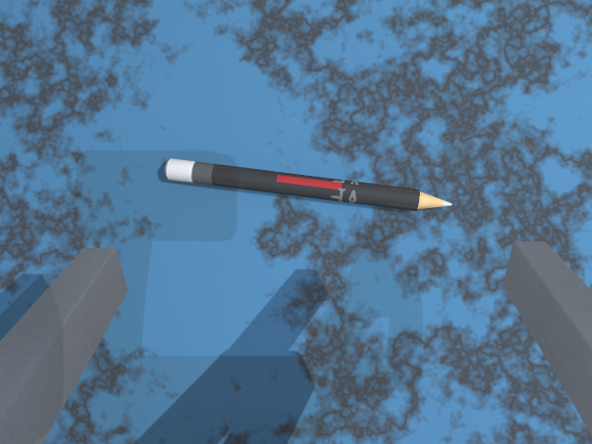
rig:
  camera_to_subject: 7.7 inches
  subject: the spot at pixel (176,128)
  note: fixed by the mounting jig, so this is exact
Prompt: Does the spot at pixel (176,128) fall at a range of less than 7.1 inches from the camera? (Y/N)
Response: N.

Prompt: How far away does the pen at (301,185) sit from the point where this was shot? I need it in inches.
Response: About 7.1 inches.

